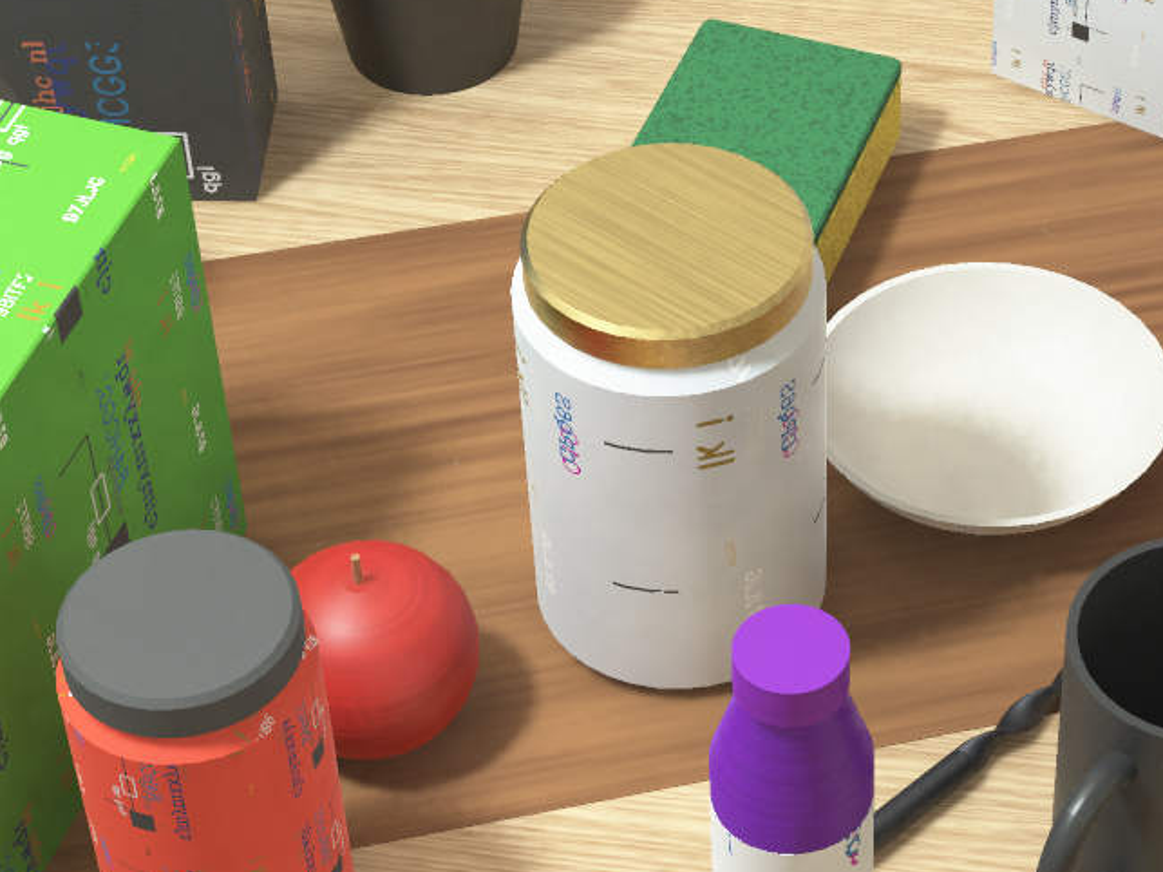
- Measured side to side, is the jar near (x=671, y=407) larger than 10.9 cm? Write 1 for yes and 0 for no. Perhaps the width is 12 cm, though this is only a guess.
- 0
